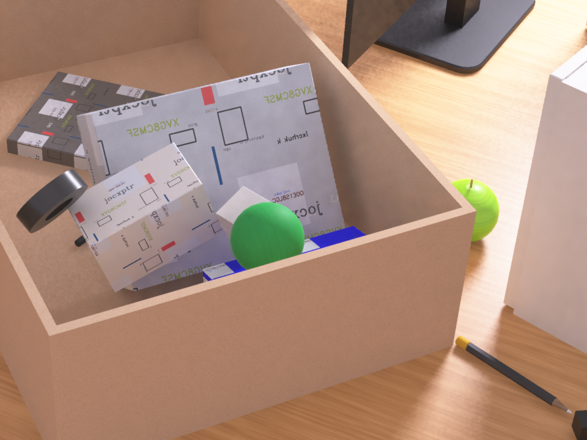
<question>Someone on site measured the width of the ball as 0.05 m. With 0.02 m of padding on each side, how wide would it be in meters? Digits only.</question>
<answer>0.09</answer>
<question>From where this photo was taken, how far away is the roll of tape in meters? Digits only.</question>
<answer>0.97</answer>
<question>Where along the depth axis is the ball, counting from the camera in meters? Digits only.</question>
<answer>0.97</answer>
